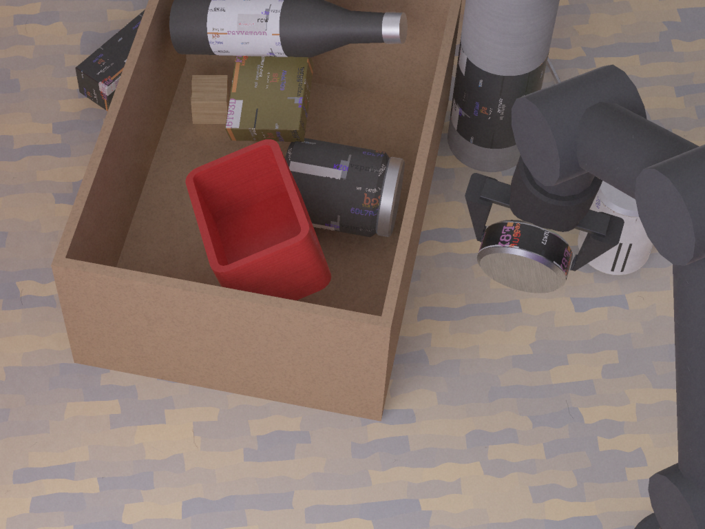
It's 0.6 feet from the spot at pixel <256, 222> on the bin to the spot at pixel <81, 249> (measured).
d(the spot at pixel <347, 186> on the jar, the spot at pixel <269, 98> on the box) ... 0.4 feet
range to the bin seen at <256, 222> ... 4.9 feet
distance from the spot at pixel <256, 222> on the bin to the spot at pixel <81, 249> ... 0.6 feet
